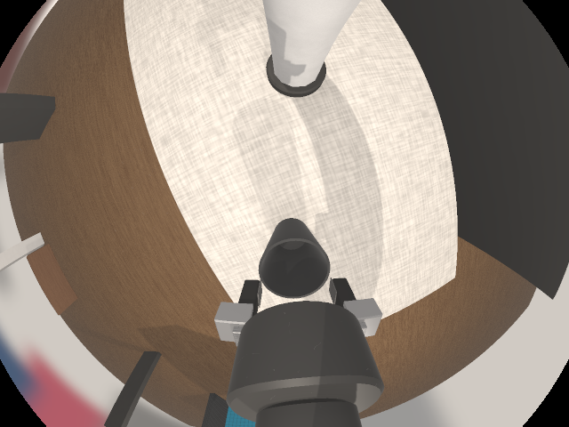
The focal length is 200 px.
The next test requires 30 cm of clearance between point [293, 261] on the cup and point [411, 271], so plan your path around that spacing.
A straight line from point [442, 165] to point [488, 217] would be 27.3 cm long.
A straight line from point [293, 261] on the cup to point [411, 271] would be 26.8 cm long.
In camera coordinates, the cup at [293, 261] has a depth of 29.8 cm.
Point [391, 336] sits 131.4 cm from the camera.
